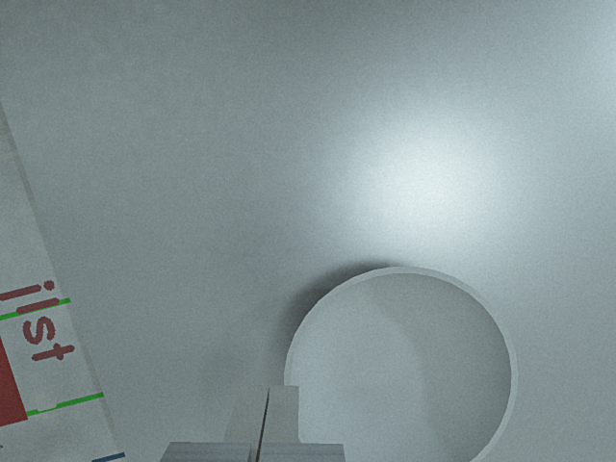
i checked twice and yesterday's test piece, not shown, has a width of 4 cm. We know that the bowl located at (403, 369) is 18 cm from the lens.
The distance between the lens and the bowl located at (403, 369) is 18 cm.
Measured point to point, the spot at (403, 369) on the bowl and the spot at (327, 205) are 8 cm apart.
